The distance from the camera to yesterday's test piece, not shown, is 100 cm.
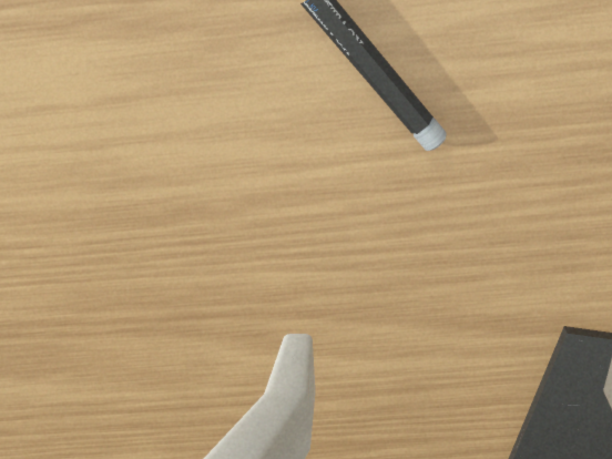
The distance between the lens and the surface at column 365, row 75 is 21.7 cm.
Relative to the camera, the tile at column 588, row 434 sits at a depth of 29.7 cm.
